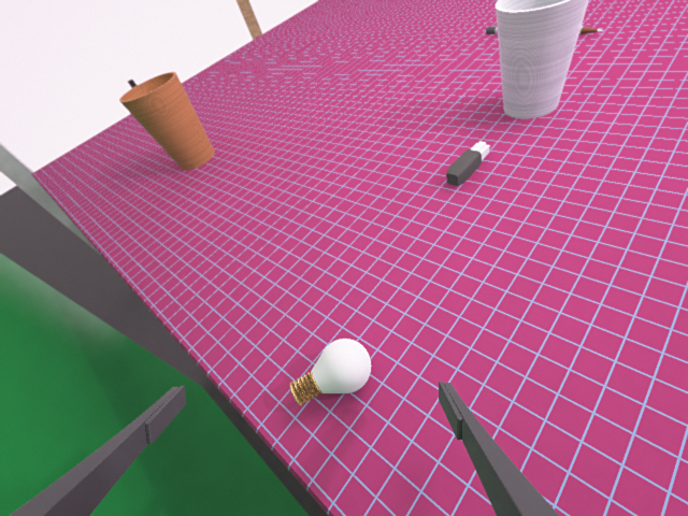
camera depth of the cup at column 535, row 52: 10.6 inches
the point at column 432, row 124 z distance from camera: 14.1 inches
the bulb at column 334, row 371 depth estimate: 6.9 inches
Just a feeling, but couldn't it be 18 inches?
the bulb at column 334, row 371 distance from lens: 6.9 inches
